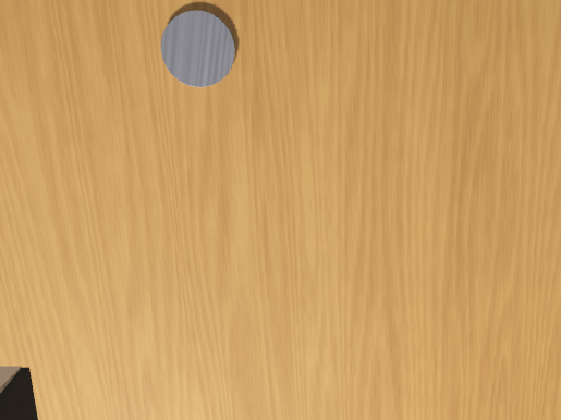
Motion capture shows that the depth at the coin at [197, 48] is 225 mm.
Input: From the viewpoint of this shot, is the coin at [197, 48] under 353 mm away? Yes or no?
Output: Yes
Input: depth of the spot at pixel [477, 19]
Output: 218 mm
